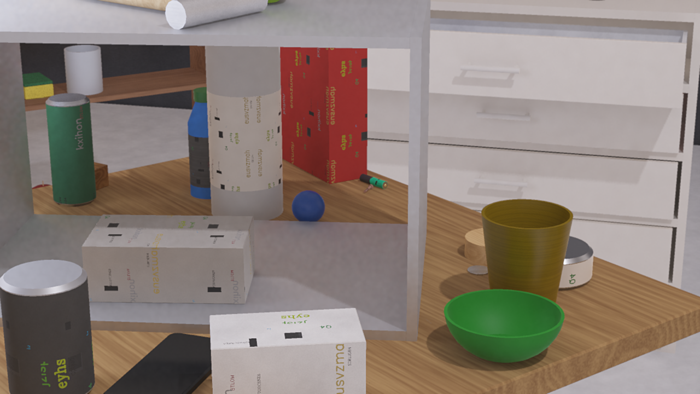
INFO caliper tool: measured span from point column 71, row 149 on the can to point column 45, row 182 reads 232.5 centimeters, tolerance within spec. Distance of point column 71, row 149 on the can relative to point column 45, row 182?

It comes to 232.5 centimeters.

